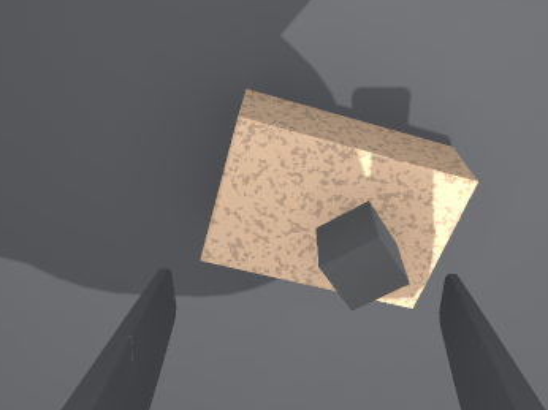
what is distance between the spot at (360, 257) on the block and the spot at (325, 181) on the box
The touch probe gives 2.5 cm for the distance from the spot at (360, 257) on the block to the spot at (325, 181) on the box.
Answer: 2.5 cm
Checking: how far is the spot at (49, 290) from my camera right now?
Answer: About 20.4 cm
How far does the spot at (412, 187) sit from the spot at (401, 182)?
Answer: About 0.4 cm
